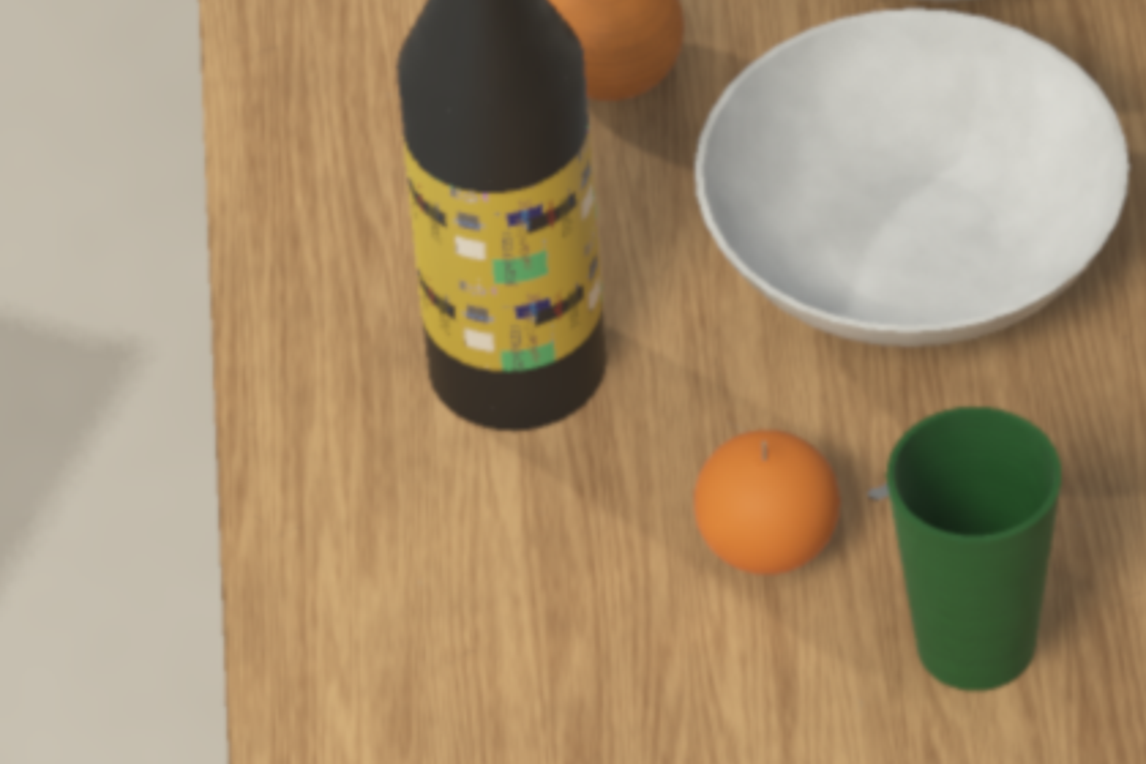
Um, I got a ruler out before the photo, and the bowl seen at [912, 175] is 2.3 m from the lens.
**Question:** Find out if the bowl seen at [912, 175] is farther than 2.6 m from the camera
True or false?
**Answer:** false

